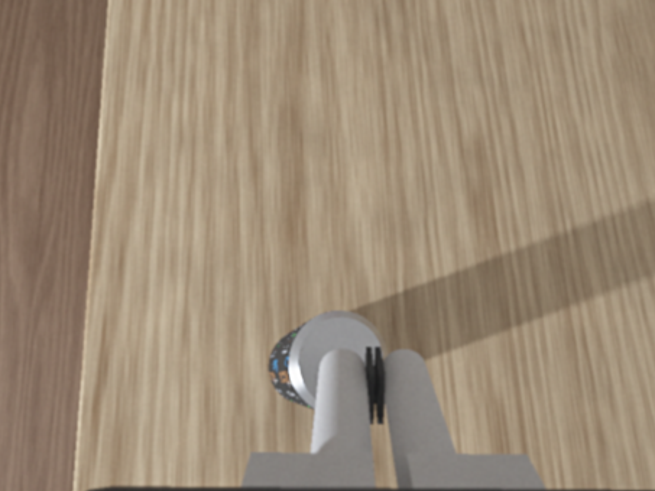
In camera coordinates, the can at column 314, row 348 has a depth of 29 cm.
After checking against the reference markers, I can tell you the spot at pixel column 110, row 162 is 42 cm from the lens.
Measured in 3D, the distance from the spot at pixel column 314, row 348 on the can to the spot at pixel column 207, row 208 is 18 cm.
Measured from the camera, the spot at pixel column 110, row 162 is 42 cm away.
